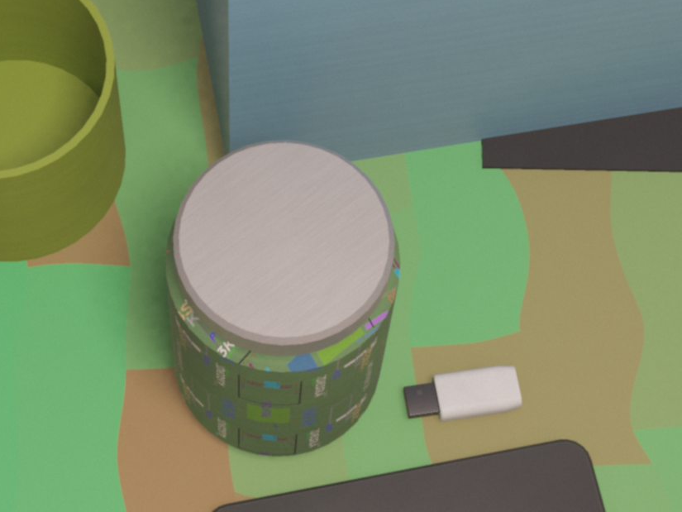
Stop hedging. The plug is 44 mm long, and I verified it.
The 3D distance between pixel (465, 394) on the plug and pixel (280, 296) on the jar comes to 137 mm.
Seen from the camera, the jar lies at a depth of 662 mm.
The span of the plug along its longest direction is 44 mm.
